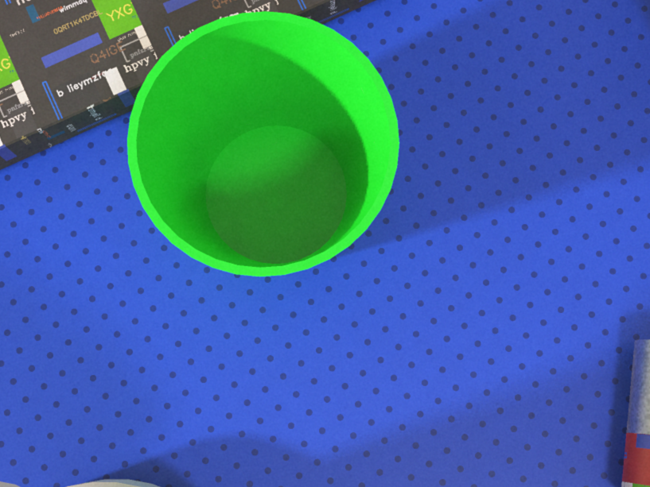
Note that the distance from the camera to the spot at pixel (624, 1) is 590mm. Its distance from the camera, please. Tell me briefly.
I'll go with the given 590mm.
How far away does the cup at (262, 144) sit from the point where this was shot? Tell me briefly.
576mm from the camera.
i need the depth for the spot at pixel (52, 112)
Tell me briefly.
The depth is 553mm.
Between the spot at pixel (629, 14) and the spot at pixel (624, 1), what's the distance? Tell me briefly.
I get 7mm.
